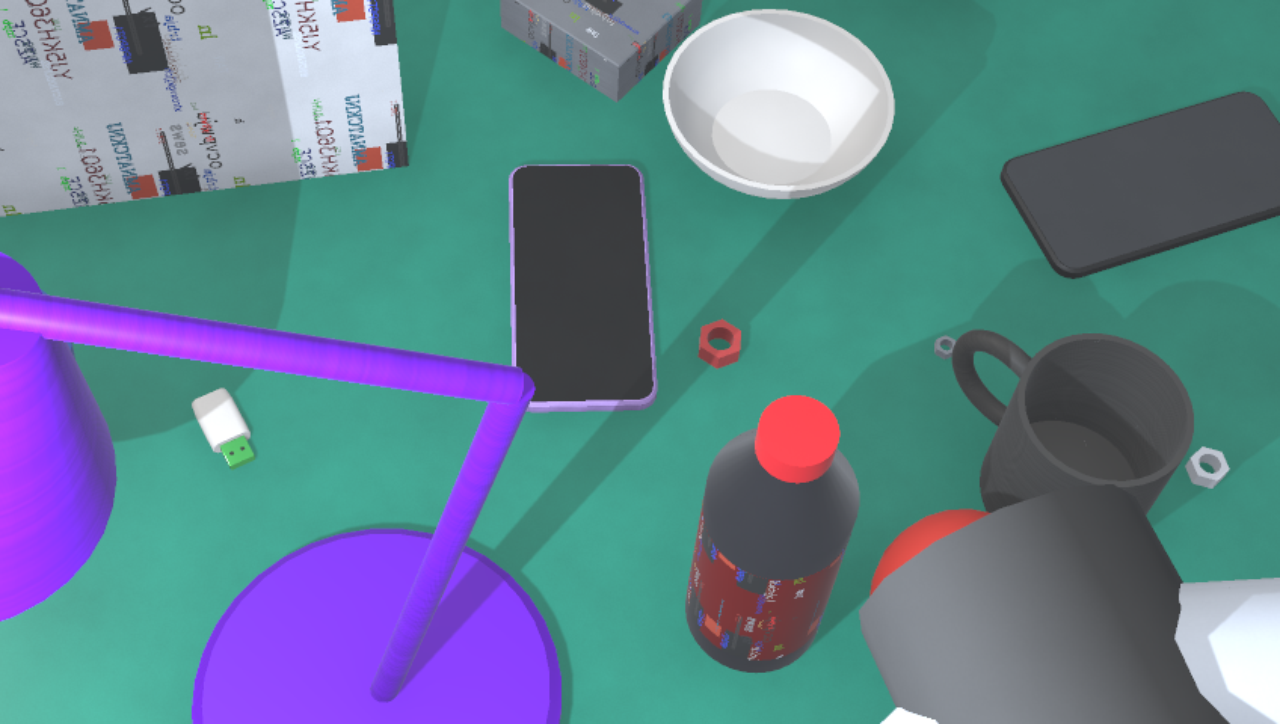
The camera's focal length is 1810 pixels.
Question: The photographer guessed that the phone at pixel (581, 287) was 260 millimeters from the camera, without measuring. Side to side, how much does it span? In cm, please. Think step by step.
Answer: Depth ≈ 87.9 cm
Endpoints: (510, 289), (649, 286)
Size in the image = sqrt((649 - 510)^2 + (289 - 286)^2) = 139 px
Real size = depth * size in the image / focal length = 87.9 * 139 / 1810 = 6.8 cm
